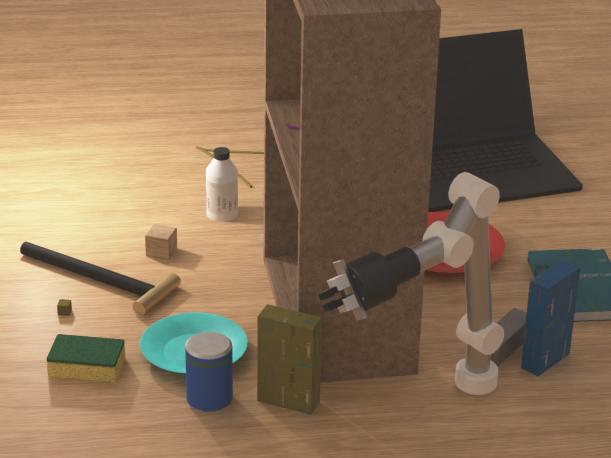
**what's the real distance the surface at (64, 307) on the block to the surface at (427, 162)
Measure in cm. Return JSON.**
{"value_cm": 72}

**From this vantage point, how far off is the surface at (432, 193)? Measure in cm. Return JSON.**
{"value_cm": 318}

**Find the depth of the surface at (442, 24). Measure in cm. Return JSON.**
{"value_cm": 392}

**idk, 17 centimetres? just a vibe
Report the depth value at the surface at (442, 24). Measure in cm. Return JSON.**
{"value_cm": 392}

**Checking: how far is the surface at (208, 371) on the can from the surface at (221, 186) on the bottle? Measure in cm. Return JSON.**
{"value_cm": 60}

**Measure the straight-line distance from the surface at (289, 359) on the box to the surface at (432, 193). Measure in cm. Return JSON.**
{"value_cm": 75}

